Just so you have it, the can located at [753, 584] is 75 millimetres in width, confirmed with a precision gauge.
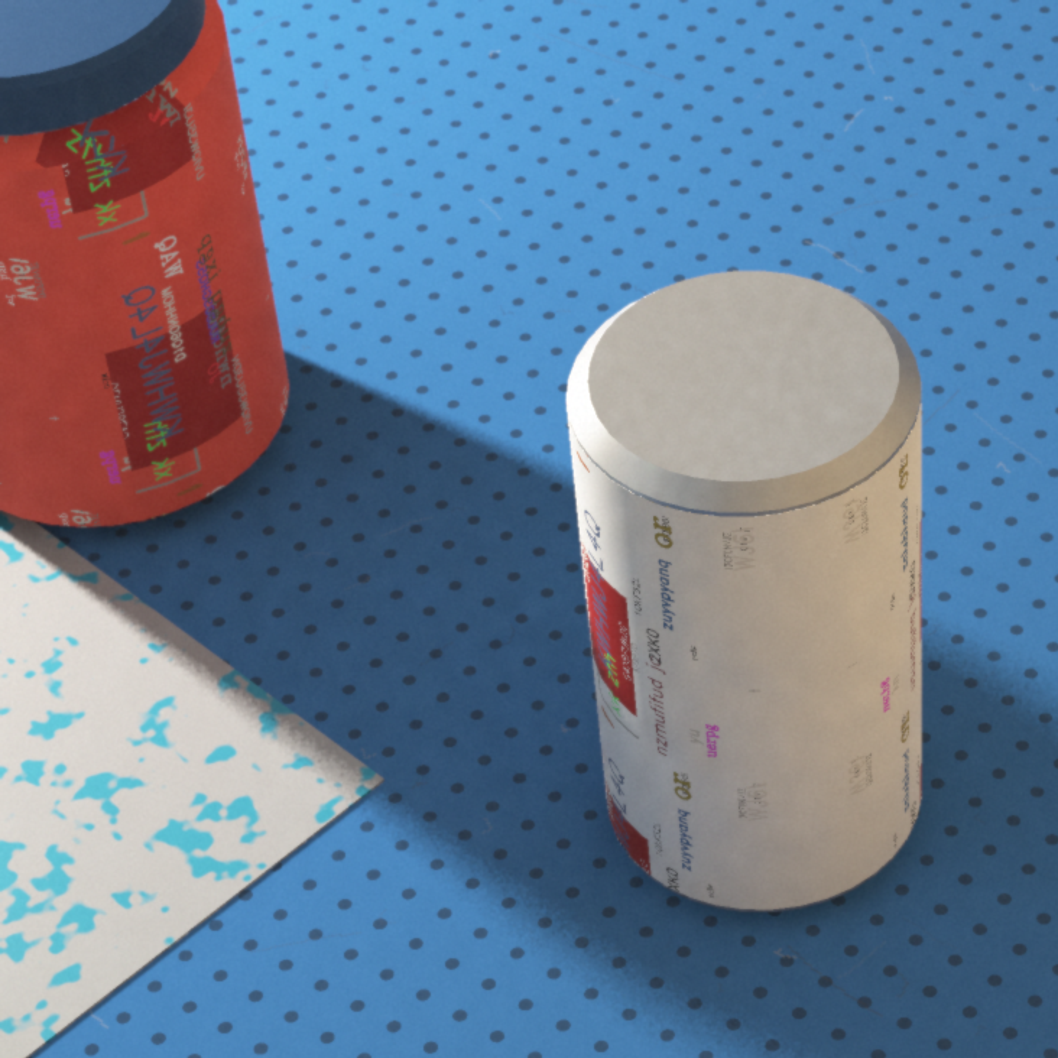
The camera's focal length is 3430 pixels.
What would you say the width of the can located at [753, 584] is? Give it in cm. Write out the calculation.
True size ≈ 7.5 cm (as stated)
So the width is 7.5 cm.
